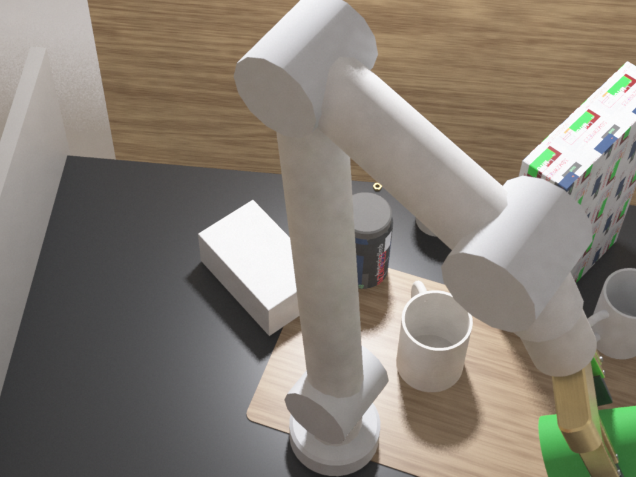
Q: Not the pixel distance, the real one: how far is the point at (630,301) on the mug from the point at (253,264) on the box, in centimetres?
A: 45.8 centimeters.
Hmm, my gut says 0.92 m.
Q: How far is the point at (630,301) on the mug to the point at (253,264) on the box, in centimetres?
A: 45.8 centimeters.
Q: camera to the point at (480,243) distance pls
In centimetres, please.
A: 90.6 centimeters.
